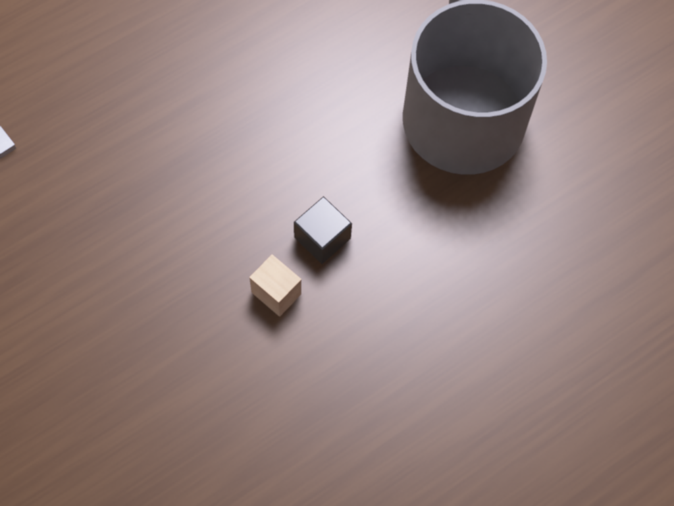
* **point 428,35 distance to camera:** 83.3 cm
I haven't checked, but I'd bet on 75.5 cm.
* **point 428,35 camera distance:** 83.3 cm
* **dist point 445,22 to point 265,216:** 17.9 cm
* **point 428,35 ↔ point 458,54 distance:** 5.2 cm
